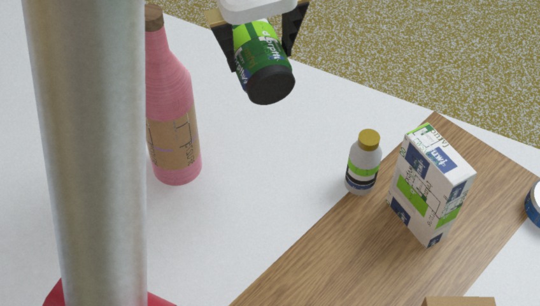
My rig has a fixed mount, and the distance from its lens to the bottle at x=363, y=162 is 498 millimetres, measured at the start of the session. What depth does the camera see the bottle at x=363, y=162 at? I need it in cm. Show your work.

Distance from the camera: about 49.8 cm, as given
Answer: 49.8 cm
